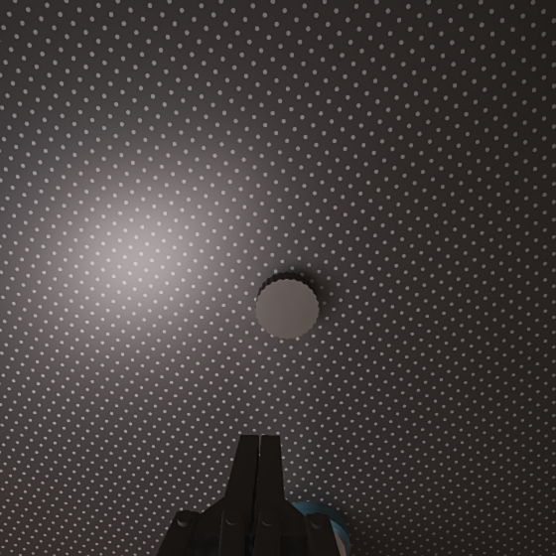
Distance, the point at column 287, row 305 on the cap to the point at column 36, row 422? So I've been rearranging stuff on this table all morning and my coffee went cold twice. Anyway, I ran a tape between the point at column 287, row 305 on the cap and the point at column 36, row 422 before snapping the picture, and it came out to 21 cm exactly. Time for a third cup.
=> It comes to 21 cm.
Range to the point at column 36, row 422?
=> It's 28.4 cm away.
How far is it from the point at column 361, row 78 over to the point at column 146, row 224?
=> 15.6 cm
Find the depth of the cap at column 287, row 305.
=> The depth is 24 cm.
